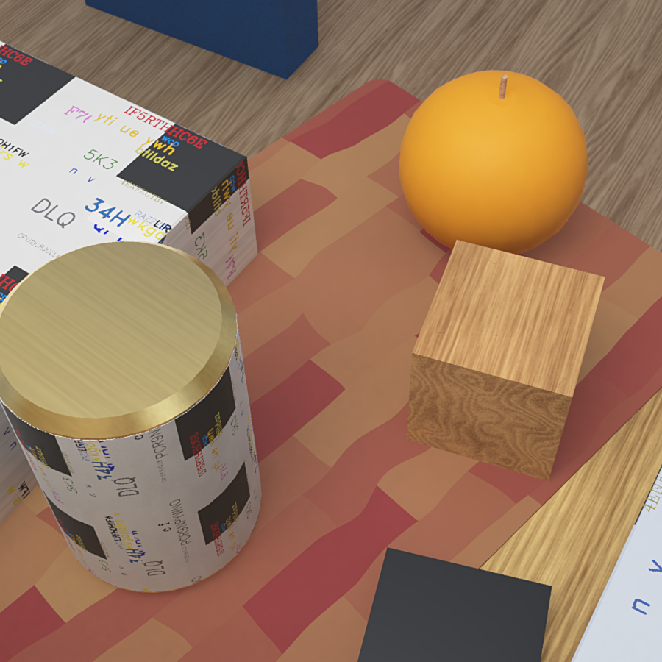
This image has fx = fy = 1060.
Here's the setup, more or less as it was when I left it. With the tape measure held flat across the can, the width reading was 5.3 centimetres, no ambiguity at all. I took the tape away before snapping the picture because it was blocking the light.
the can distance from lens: 21.6 centimetres
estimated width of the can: 5.3 centimetres
